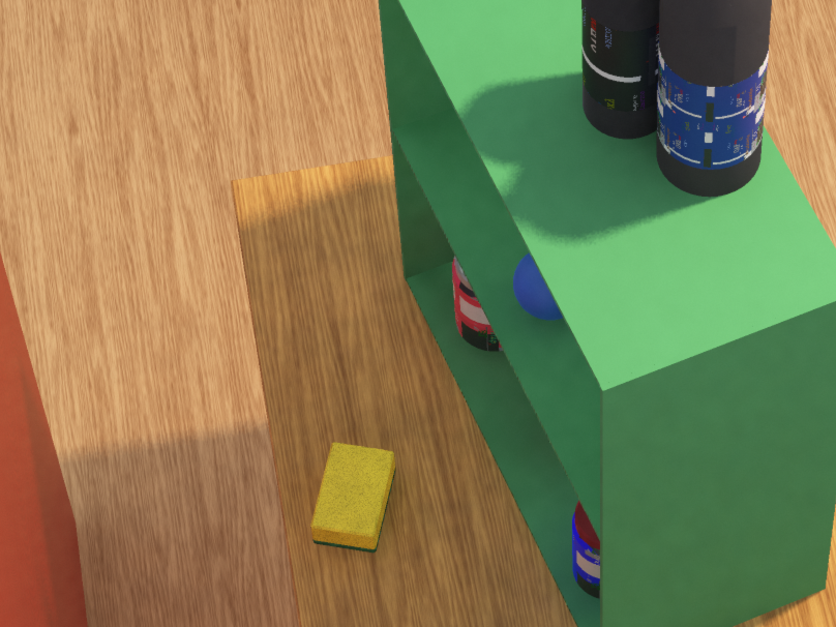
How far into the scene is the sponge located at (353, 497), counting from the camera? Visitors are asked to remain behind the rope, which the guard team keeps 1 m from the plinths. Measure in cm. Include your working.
Real size ≈ 10.1 cm
Edges: (341, 546), (365, 447)
Size in pixels = √((365 − 341)² + (546 − 447)²) = 102 px
Focal length ≈ 3290 px
Distance = focal length × real size / size in pixels = 3290 × 10.1 / 102 = 325.8 cm
